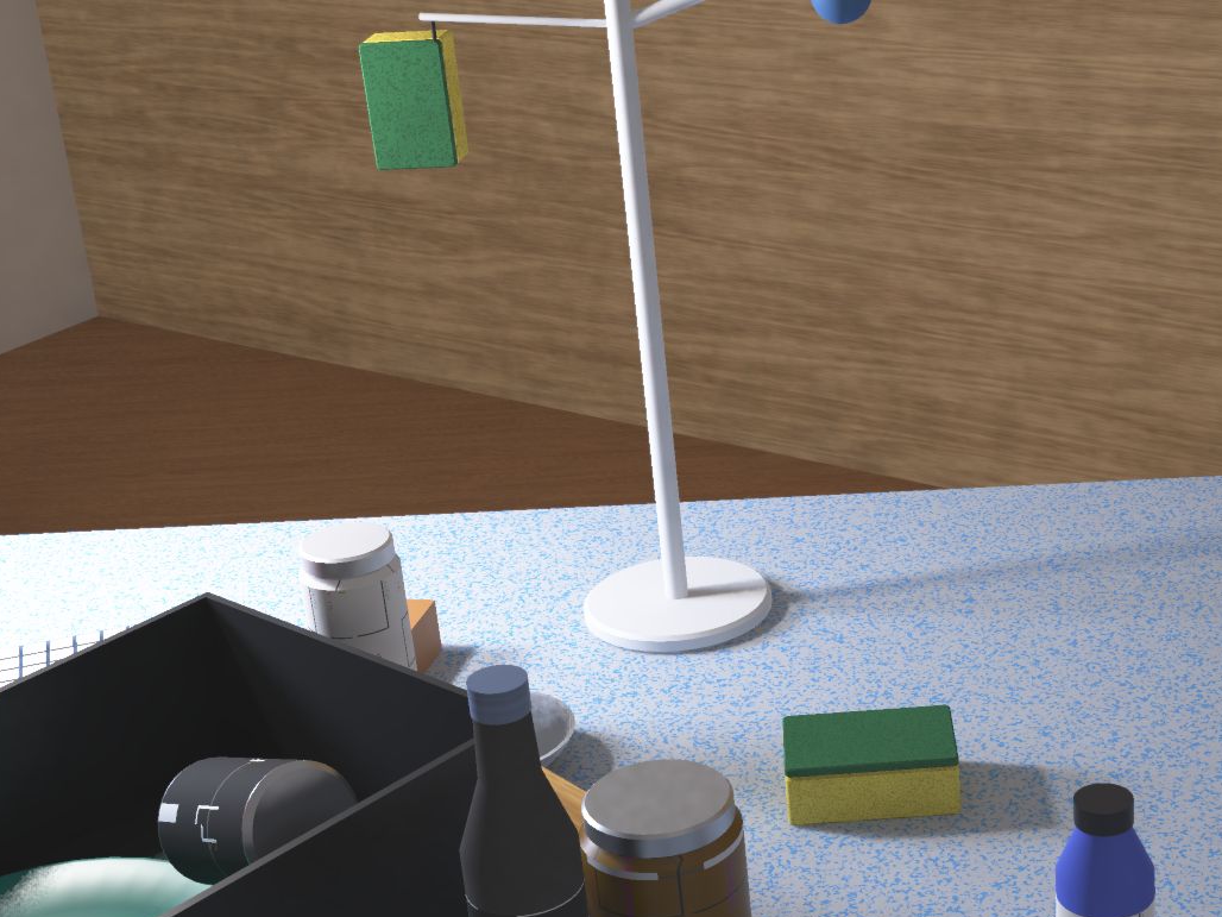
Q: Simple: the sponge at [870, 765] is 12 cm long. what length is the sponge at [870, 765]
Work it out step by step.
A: Actual size = 12.0 cm (as stated)
There's nothing to calculate: the length is 12.0 cm.
